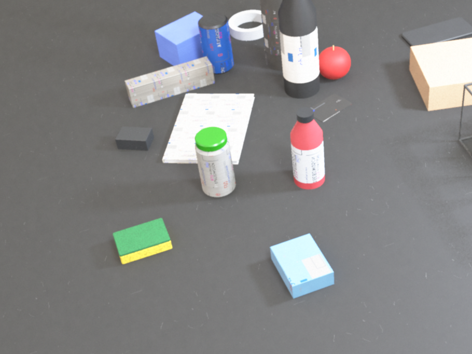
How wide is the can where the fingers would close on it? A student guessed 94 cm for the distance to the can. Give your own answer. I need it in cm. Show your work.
Depth ≈ 169.9 cm
Edge pixels: (201, 45), (230, 41)
Apparent size = √((230 − 201)² + (45 − 41)²) = 29 px
Focal length ≈ 770 px
Real size = depth × apparent size ÷ focal length = 169.9 × 29 ÷ 770 = 6.4 cm
